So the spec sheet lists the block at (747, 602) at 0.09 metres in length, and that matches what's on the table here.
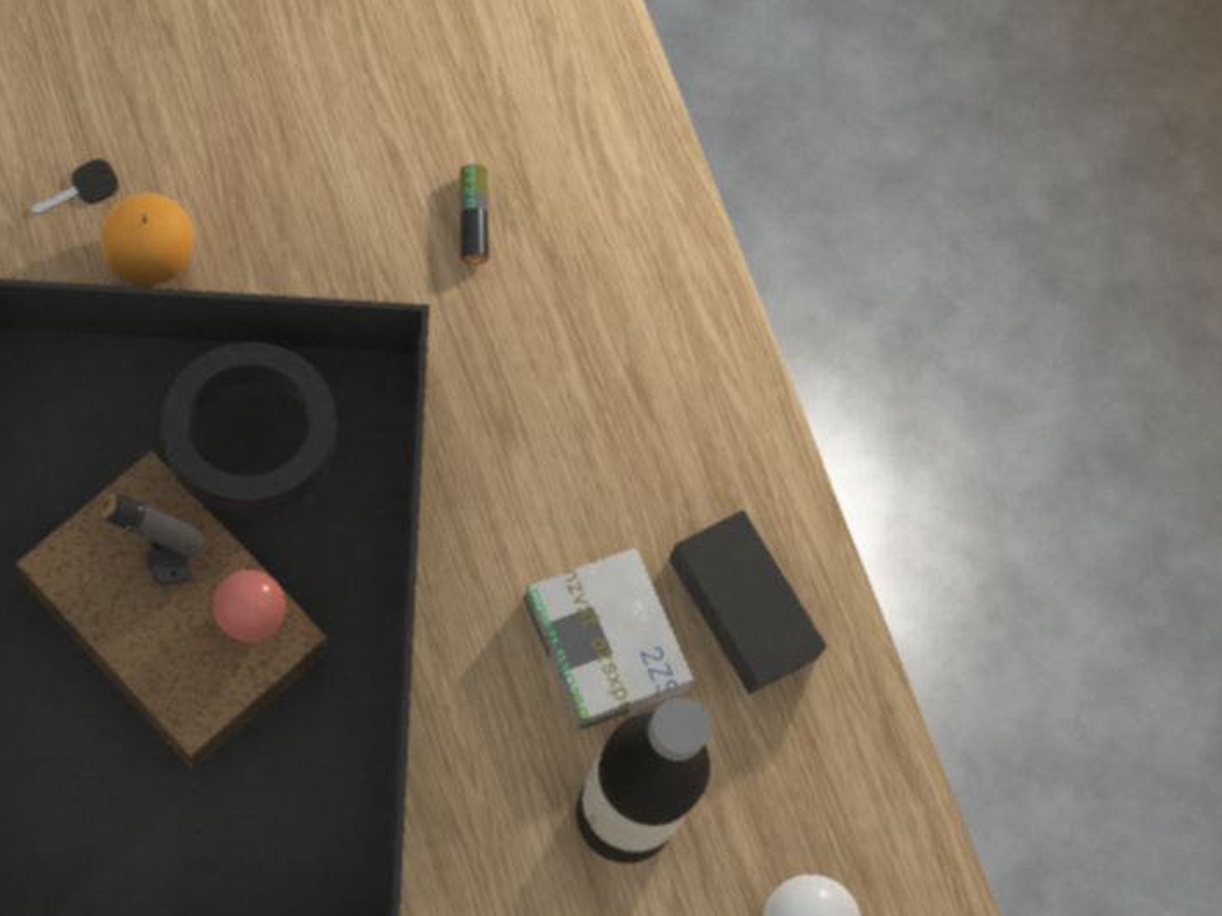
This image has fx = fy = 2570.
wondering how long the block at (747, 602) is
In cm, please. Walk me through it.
Real span ≈ 9.0 cm (your figure)
There's nothing to calculate: the length is 9.0 cm.
